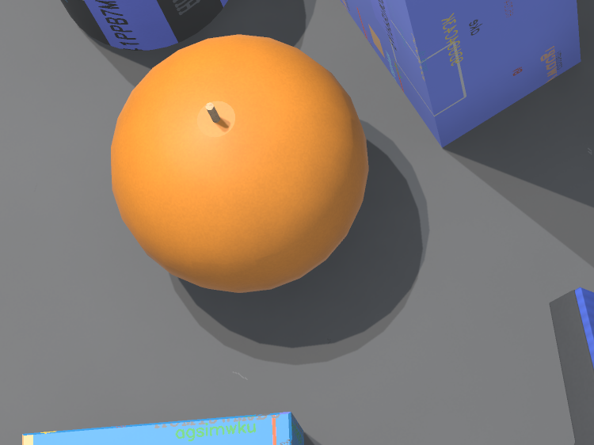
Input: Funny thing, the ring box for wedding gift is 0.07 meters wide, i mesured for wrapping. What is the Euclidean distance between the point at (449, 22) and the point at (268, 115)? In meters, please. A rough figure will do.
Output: ~0.06 meters
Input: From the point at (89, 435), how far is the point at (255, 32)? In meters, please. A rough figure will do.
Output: ~0.16 meters
